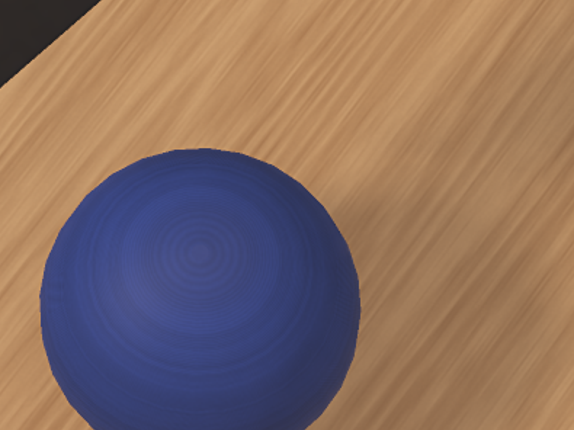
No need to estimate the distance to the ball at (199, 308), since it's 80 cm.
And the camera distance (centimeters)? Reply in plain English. Relative to the camera, the ball at (199, 308) sits at a depth of 80 cm.
